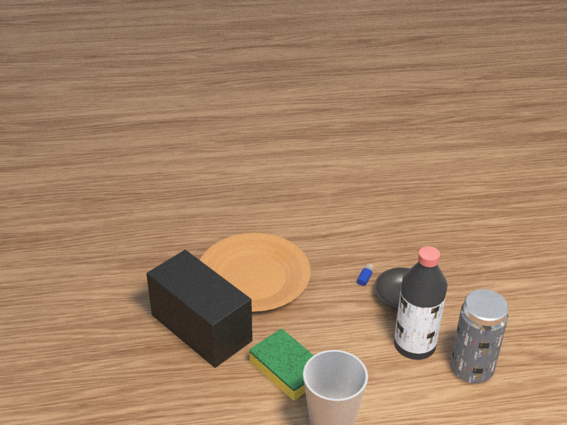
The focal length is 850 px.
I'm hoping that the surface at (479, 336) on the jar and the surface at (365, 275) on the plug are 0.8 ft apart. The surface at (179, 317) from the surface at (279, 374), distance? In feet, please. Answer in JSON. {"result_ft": 0.6}
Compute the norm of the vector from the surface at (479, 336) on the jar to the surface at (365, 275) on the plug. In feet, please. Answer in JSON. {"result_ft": 0.9}
